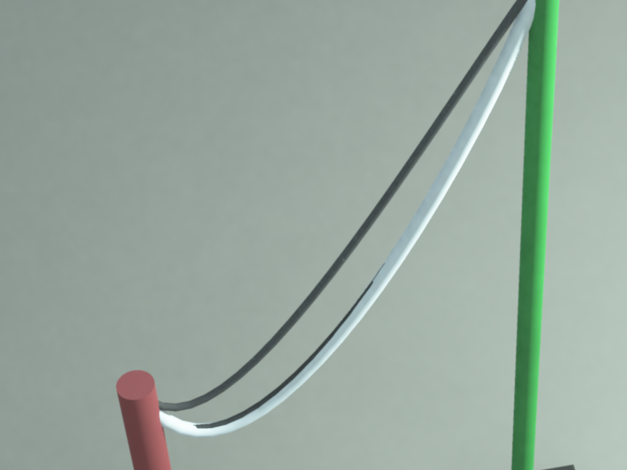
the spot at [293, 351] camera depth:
1.155 meters.
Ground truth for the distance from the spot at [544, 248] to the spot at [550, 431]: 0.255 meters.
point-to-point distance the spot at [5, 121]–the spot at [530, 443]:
0.549 meters.
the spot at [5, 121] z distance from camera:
1.336 meters.
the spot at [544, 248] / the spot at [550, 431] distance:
0.255 meters.
